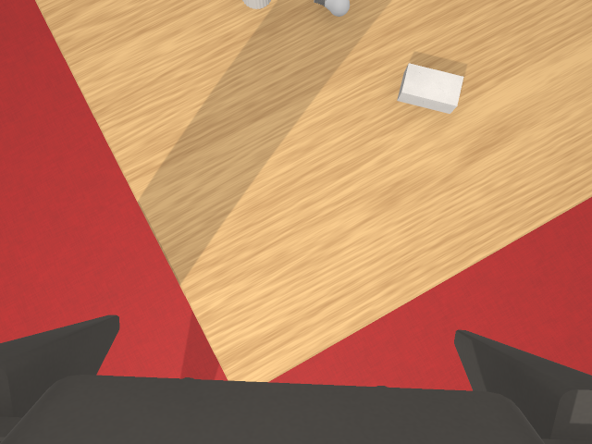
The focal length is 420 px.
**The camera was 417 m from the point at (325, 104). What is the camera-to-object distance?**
Roughly 417 millimeters. The 417 m figure must have the wrong number or unit.

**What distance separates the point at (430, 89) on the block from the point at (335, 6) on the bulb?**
124 millimeters

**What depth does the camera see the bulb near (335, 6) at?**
413 millimeters

